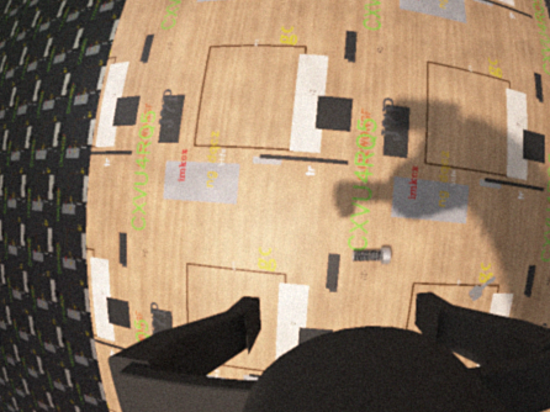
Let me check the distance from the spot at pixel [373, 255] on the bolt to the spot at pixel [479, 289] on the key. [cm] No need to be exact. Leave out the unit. 19
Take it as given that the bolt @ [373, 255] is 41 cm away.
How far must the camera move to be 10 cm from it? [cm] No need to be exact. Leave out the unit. 31
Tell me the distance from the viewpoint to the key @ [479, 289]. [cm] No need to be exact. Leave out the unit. 40
